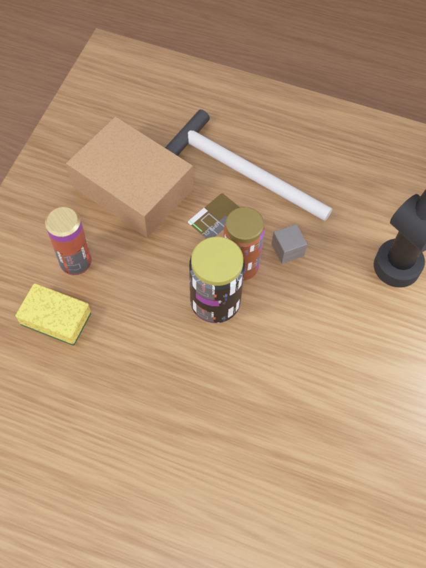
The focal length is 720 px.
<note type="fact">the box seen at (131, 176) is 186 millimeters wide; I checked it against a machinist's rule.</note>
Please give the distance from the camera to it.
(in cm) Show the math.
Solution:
Physical span ≈ 18.6 cm (your figure)
Opposite edges: (86, 144), (176, 206)
Span in the image = √((176 − 86)² + (206 − 144)²) = 109 px
Distance = focal length × physical span ÷ span in the image = 720 × 18.6 ÷ 109 = 122.9 cm
